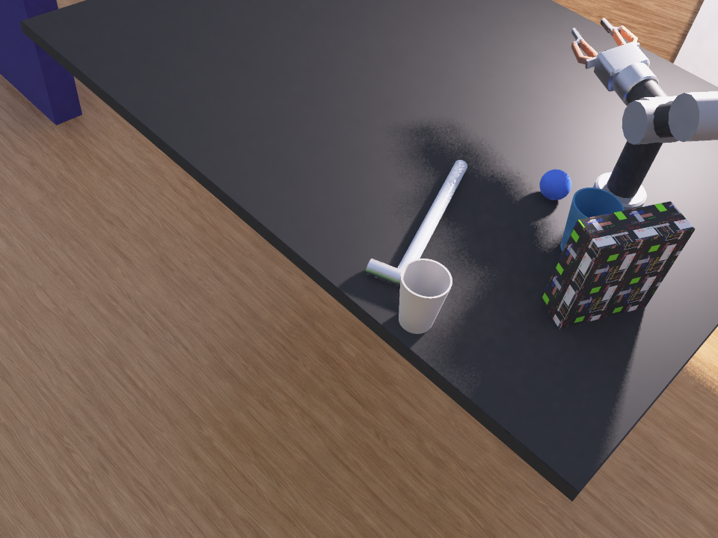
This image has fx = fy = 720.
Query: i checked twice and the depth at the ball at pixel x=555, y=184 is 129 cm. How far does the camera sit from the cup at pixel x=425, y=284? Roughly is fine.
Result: About 109 cm
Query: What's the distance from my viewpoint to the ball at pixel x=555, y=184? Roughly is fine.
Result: 129 cm
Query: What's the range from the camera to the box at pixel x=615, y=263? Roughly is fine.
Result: About 103 cm
